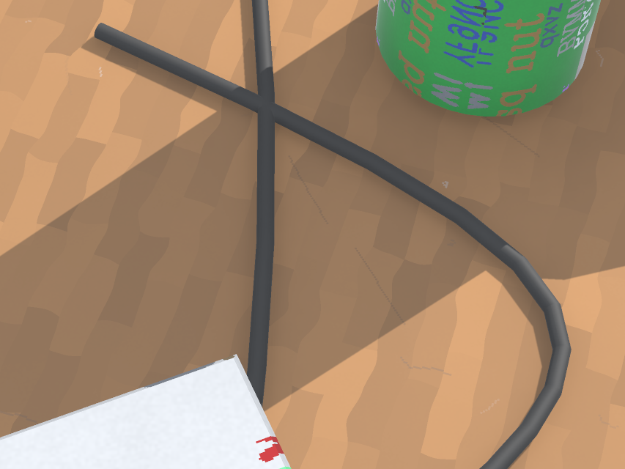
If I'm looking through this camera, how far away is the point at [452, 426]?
around 468 mm
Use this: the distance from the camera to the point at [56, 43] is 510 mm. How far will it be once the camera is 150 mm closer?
360 mm
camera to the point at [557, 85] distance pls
around 495 mm
